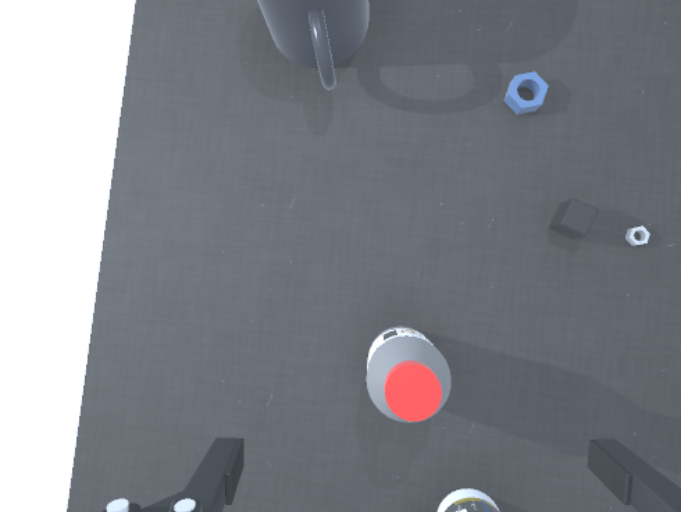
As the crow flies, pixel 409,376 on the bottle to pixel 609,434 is 19.9 centimetres.
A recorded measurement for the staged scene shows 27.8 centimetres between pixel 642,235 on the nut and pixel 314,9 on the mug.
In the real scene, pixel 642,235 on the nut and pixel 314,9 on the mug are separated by 27.8 centimetres, point to point.
